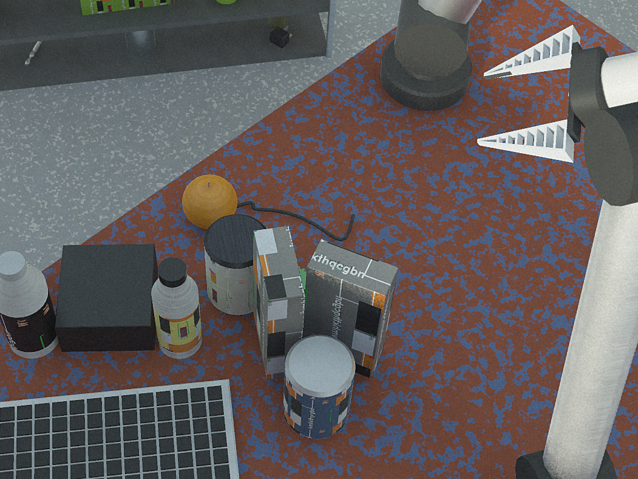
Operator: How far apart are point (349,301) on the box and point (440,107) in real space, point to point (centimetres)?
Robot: Approximately 44 centimeters
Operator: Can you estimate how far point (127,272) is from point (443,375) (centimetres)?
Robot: Approximately 38.4 centimeters
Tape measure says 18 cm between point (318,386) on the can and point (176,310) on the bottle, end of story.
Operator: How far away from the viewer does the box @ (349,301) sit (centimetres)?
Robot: Approximately 119.5 centimeters
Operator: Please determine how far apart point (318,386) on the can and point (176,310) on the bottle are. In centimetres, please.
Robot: 18 centimeters
